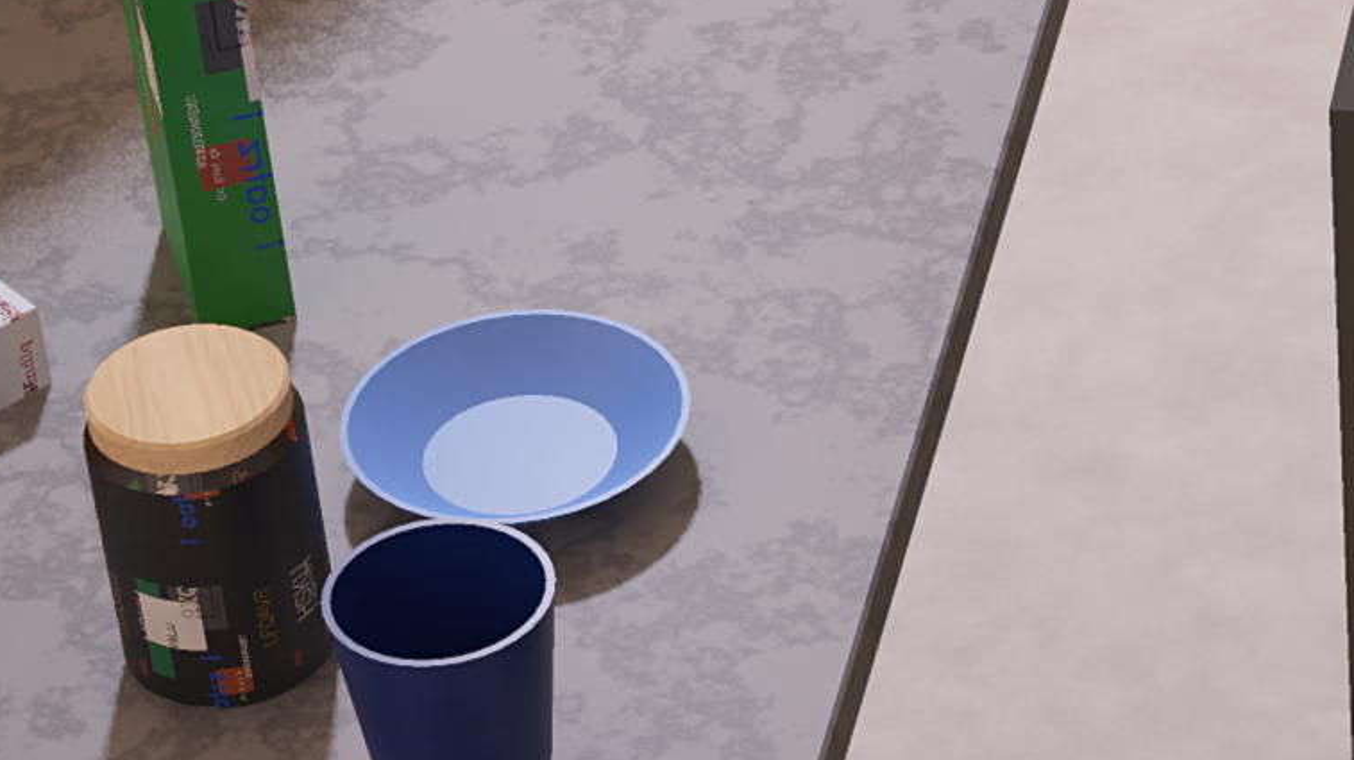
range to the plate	245 centimeters
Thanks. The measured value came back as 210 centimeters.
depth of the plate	210 centimeters
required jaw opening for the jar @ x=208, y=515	7 centimeters
